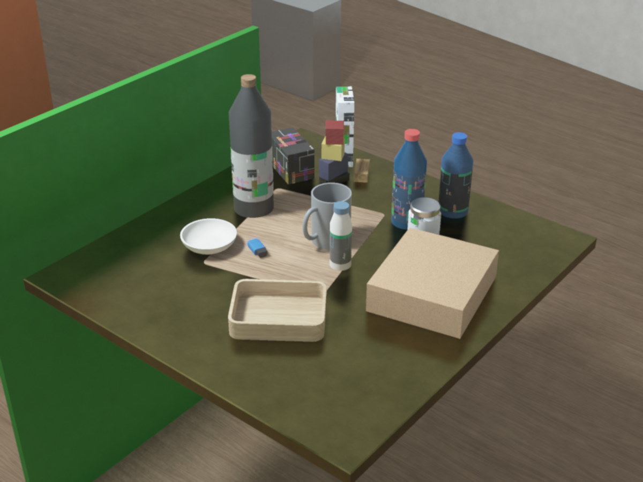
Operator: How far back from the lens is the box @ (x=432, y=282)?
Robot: approximately 1.8 meters
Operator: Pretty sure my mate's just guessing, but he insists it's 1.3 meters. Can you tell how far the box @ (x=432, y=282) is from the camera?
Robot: approximately 1.8 meters
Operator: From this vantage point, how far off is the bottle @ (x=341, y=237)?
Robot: approximately 1.9 meters
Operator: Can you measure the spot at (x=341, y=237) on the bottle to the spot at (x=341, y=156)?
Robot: approximately 0.34 meters
